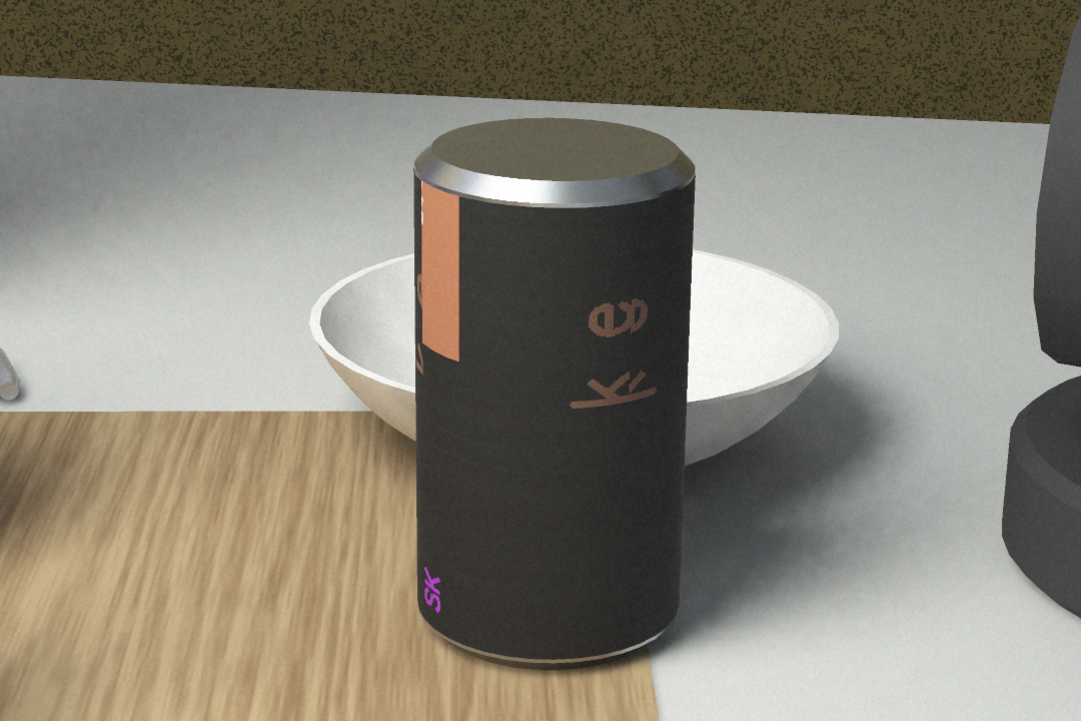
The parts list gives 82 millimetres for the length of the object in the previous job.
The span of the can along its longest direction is 133 millimetres.
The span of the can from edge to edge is 64 millimetres.
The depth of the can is 493 millimetres.
